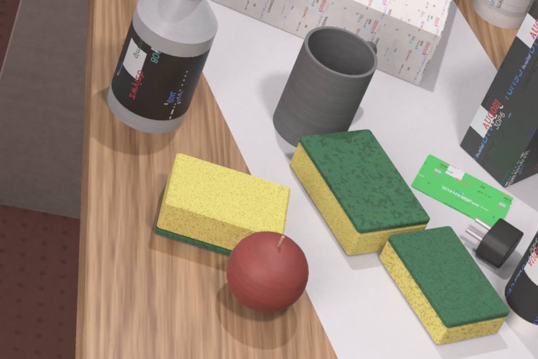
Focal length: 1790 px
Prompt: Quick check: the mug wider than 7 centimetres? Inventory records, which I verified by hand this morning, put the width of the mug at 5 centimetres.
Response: No.

